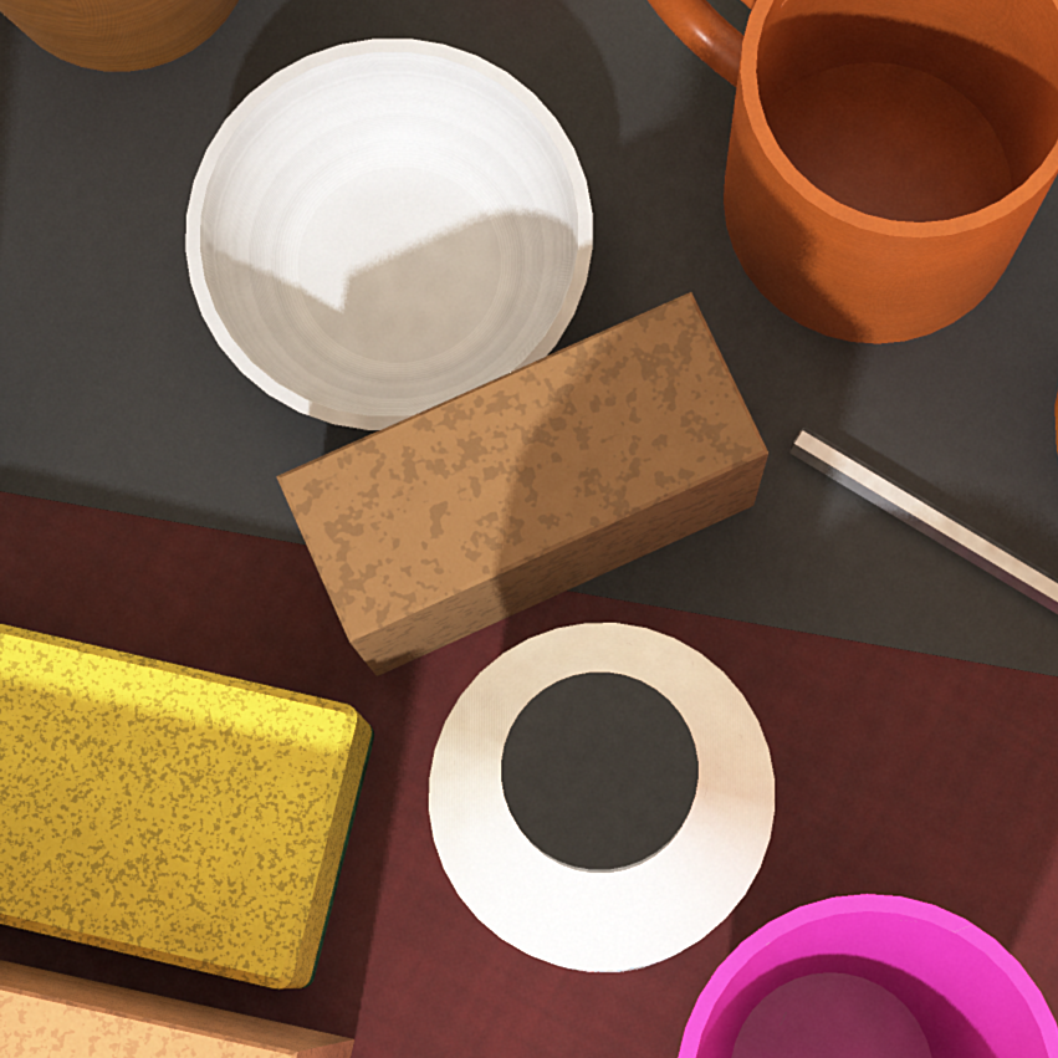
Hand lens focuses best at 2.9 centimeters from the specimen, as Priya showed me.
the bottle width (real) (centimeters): 5.8
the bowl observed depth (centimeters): 56
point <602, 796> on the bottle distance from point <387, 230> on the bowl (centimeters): 21.5
